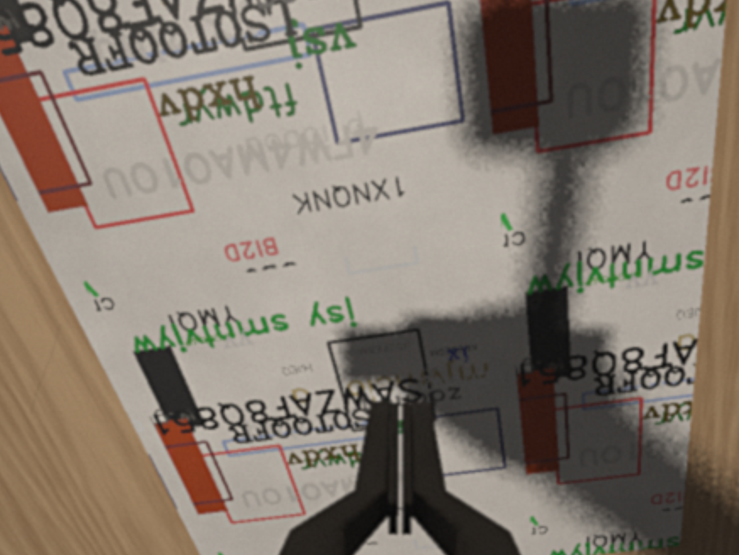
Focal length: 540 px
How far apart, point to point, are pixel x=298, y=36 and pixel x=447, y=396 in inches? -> 5.2
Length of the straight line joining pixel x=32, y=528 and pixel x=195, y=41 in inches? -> 8.7
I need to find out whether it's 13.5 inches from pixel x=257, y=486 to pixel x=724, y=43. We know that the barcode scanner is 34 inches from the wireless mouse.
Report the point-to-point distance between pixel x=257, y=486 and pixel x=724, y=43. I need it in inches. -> 8.8
